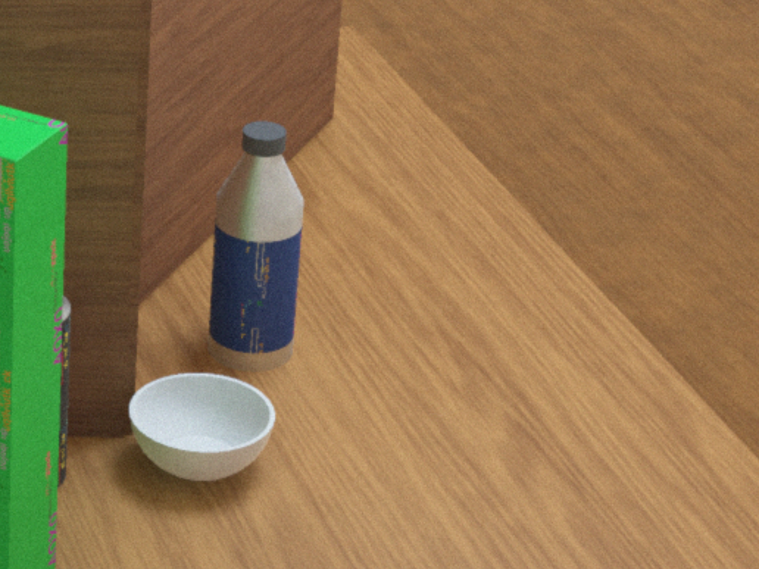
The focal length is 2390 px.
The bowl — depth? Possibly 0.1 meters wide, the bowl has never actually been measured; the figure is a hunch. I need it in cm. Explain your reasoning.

Physical size: about 9.3 cm
Opposite edges: (133, 427), (272, 427)
Apparent size = 272 - 133 = 139 px
Distance = focal length * physical size / apparent size = 2390 * 9.3 / 139 = 159.9 cm
